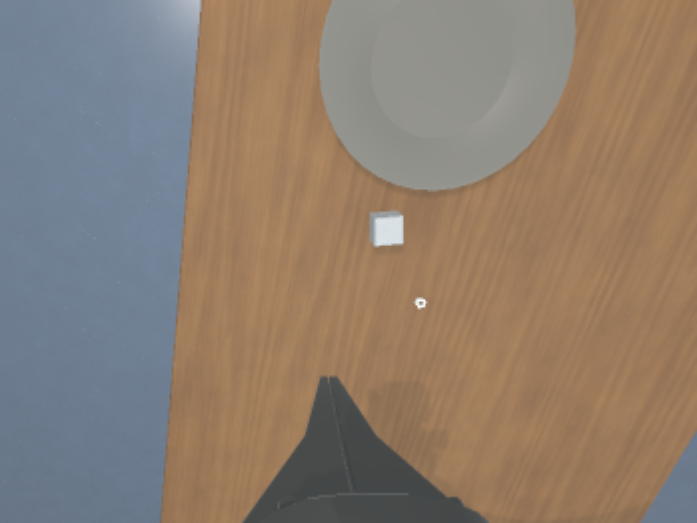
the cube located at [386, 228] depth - 40 cm
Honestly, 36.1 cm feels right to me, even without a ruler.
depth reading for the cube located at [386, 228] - 40 cm
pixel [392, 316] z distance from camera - 46.1 cm
